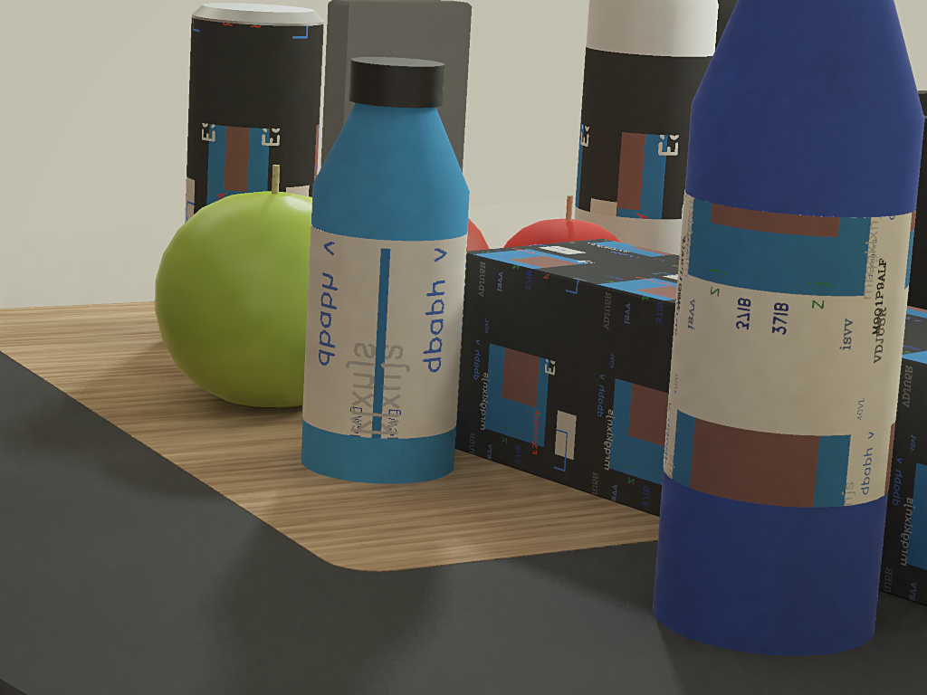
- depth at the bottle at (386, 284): 72.2 cm.
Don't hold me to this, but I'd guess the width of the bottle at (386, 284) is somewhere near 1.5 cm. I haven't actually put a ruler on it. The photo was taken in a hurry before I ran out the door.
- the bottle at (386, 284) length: 13.5 cm.
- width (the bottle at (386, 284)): 5 cm.
